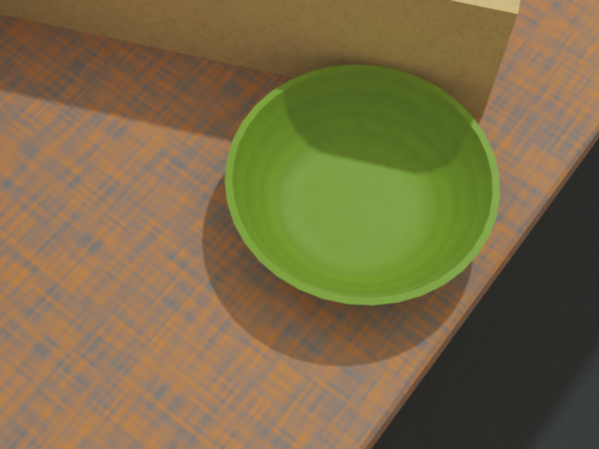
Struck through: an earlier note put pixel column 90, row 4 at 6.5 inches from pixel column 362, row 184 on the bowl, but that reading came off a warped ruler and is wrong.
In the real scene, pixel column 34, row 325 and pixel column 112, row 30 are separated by 5.8 inches, point to point.
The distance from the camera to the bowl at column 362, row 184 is 17.2 inches.
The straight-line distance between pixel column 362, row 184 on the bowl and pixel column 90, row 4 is 5.9 inches.
